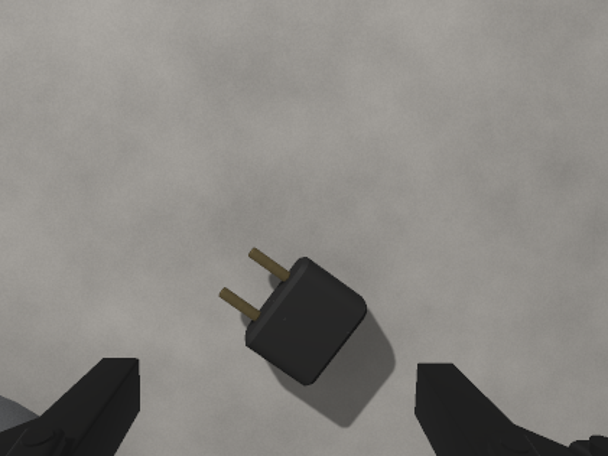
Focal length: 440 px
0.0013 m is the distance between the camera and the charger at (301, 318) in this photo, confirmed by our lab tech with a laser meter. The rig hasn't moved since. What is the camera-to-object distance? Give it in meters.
0.0013 m can't be right. It looks like about 0.161 m.
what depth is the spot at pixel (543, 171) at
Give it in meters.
Depth: 0.179 m.
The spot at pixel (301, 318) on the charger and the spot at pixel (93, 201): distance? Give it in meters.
Estimated: 0.091 m.
